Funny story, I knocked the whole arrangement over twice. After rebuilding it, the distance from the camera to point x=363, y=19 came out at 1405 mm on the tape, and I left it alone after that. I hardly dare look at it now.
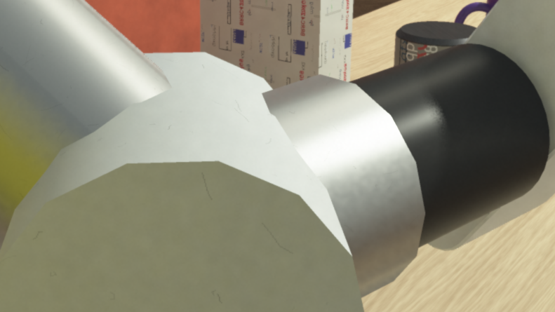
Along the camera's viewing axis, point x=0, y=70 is 298 mm out.
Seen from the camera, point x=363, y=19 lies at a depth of 1405 mm.
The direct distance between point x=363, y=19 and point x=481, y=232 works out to 987 mm.
